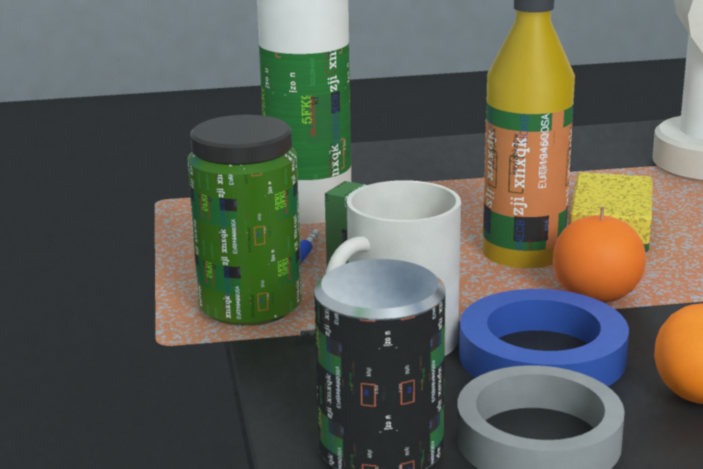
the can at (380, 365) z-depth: 67.2 centimetres
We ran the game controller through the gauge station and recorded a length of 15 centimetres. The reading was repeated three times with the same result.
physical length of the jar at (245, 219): 15.1 centimetres
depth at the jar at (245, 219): 85 centimetres
